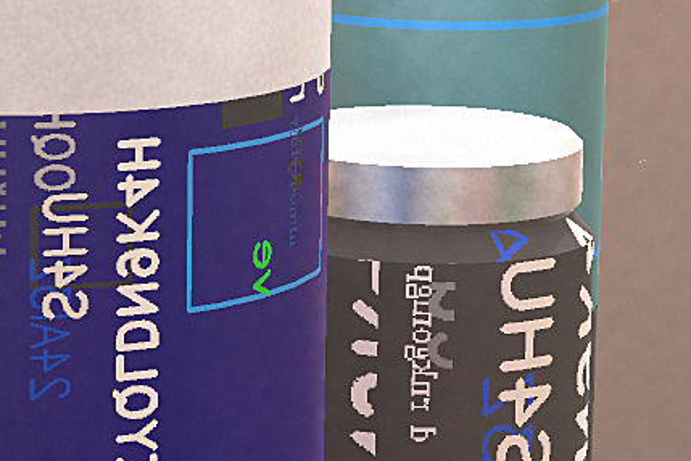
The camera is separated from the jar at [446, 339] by 74.3 cm.
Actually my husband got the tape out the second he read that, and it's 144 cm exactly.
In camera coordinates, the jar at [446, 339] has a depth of 144 cm.
